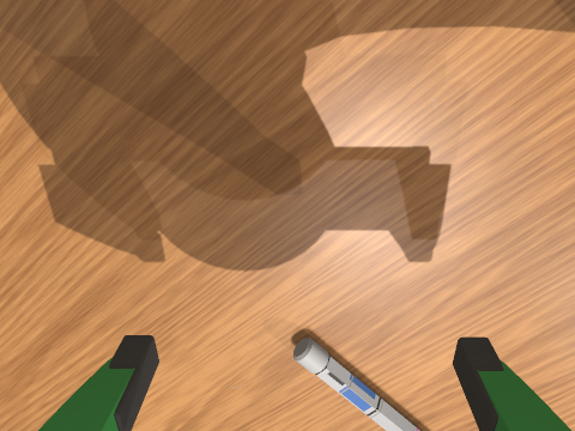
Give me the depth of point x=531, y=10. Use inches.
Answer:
3.9
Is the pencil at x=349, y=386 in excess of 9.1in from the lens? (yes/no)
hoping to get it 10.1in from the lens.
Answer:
no
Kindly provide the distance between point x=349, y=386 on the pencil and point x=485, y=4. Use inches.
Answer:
4.8
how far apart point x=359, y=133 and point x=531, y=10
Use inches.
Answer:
2
